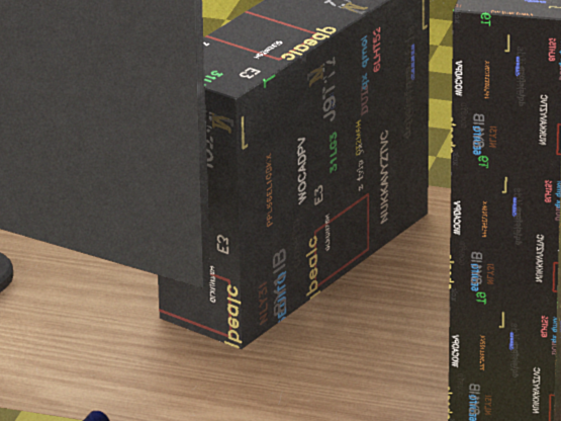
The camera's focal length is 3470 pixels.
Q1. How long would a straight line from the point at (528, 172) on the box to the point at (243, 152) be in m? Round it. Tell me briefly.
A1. approx 0.2 m

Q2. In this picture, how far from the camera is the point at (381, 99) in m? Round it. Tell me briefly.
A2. The point at (381, 99) sits about 2.1 m away.

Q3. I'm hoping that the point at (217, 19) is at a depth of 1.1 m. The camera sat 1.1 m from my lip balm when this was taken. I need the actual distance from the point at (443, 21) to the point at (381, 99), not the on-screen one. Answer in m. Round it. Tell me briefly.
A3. Around 0.3 m, point to point.

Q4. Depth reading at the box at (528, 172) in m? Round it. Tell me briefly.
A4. The box at (528, 172) sits about 1.8 m away.

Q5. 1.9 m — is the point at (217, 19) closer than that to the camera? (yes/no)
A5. no

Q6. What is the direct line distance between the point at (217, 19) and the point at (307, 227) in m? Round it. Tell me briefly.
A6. roughly 0.4 m

